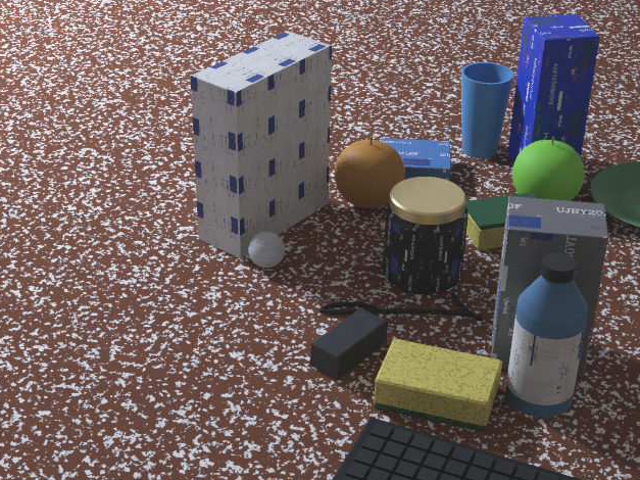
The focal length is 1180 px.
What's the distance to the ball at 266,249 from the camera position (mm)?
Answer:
1280 mm
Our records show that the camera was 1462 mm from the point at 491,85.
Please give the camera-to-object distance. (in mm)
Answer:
1462 mm
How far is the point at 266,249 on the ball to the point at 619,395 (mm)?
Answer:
400 mm
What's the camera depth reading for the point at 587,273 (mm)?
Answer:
1091 mm
